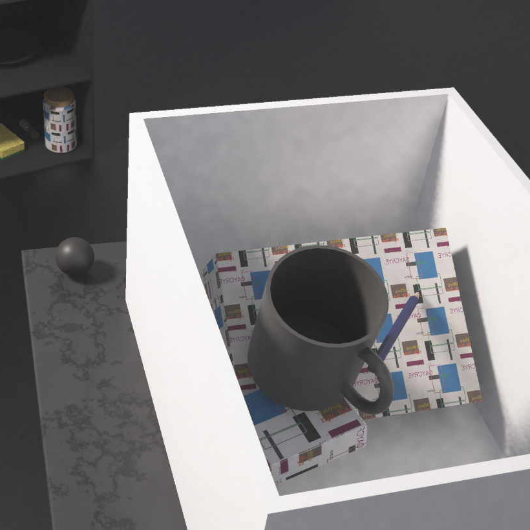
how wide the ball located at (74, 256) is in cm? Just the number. 3.9
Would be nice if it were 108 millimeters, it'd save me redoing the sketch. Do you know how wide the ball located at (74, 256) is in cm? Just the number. 3.9
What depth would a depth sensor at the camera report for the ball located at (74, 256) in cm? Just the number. 93
